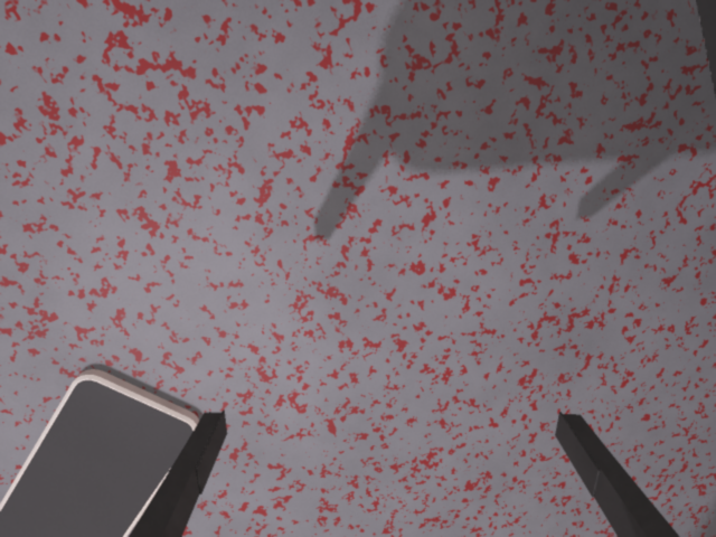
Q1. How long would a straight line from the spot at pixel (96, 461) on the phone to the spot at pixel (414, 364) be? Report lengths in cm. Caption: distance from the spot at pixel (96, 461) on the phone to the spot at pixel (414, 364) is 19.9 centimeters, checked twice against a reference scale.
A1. 19.9 centimeters.

